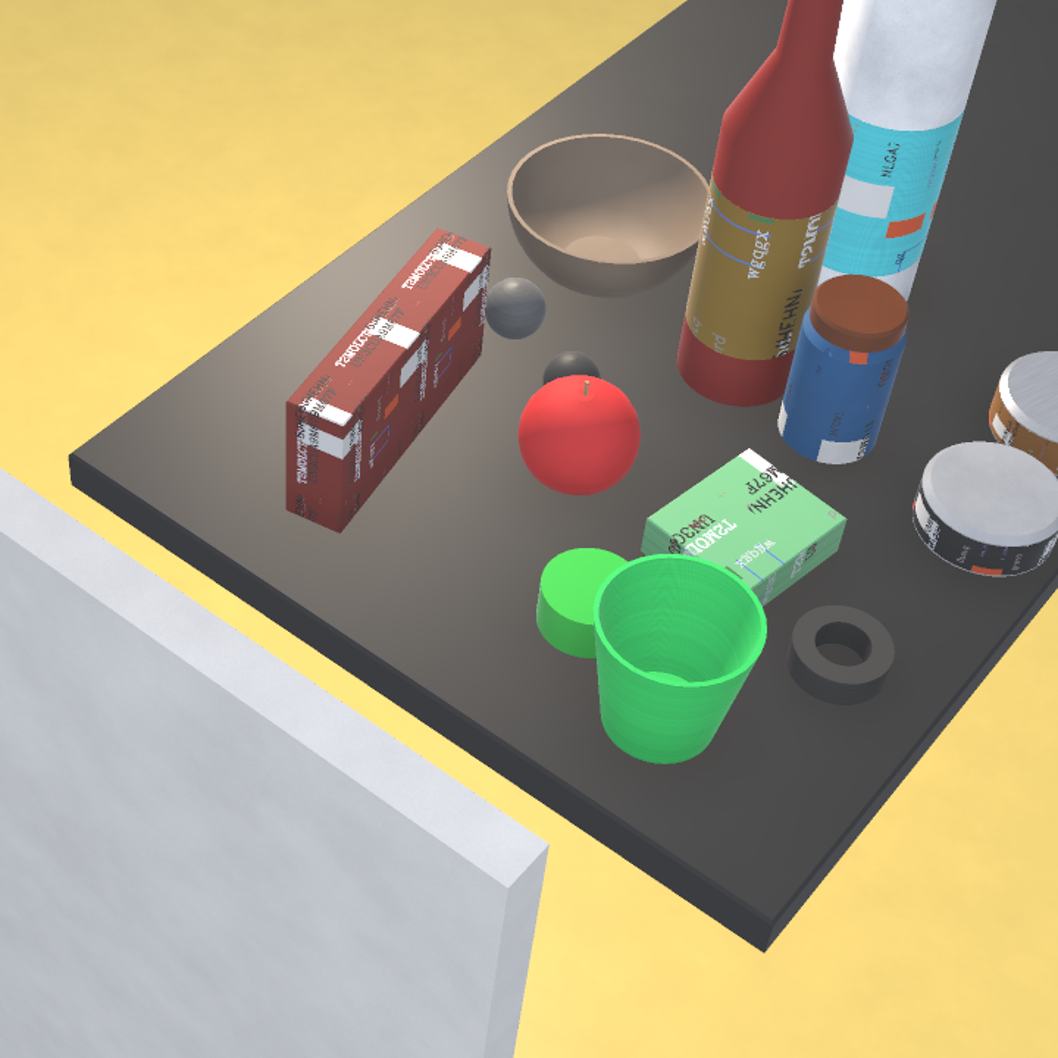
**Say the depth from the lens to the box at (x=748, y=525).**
1170mm

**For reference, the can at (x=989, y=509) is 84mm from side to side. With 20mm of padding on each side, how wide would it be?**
124mm

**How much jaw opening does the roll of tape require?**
56mm

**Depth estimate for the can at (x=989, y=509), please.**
1179mm

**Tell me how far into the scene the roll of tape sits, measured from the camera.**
1110mm

